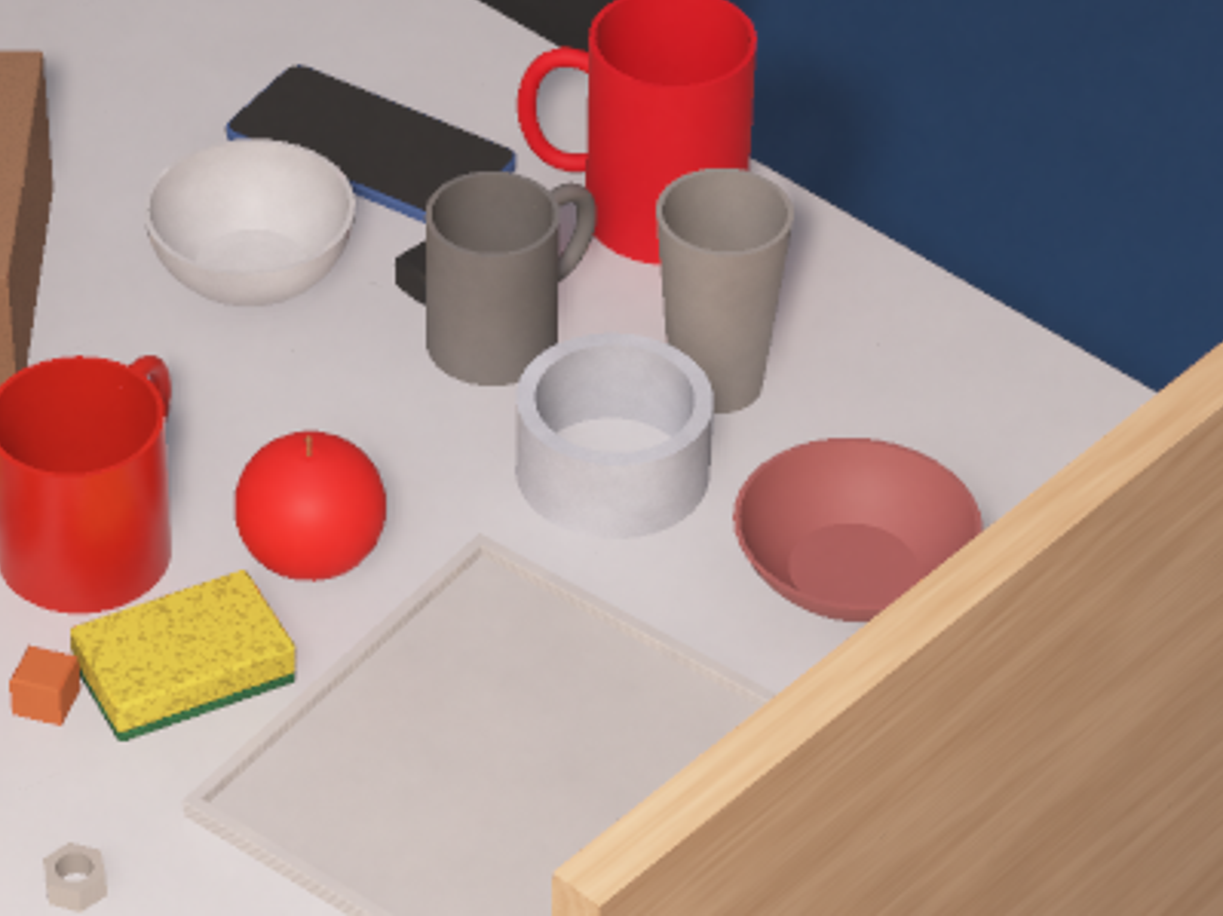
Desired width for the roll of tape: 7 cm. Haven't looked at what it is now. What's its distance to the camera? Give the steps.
Real span ≈ 9.1 cm
Edges: (516, 436), (709, 436)
Span in the image = 709 - 516 = 193 px
Focal length ≈ 4410 px
Distance = focal length × real span / span in the image = 4410 × 9.1 / 193 = 207.9 cm
